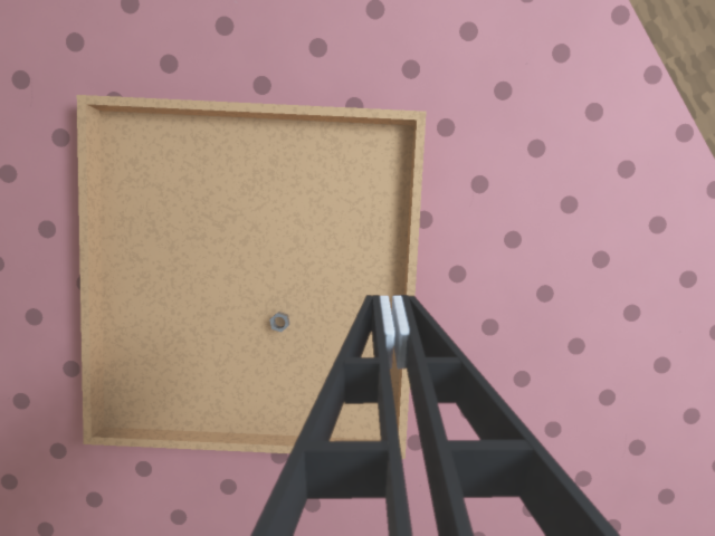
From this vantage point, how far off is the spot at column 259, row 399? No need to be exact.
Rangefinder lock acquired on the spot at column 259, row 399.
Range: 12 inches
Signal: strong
12 inches

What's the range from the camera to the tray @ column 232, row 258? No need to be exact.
12 inches

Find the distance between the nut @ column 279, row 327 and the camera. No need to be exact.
12 inches

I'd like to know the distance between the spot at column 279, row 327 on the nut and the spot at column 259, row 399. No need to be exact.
2 inches

